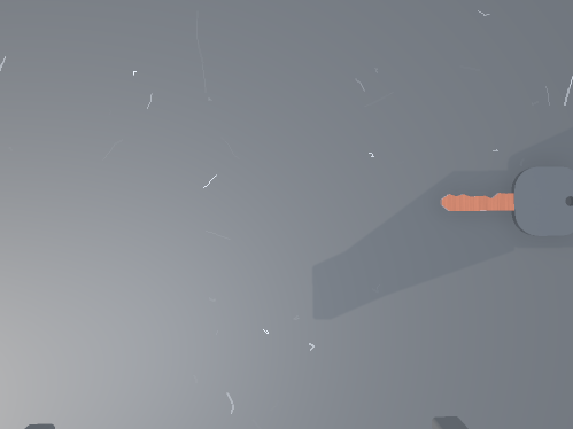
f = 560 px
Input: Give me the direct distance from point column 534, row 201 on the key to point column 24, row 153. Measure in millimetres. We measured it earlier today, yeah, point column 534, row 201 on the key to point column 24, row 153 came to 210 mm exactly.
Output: 210
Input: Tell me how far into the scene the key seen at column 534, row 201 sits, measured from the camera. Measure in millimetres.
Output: 229
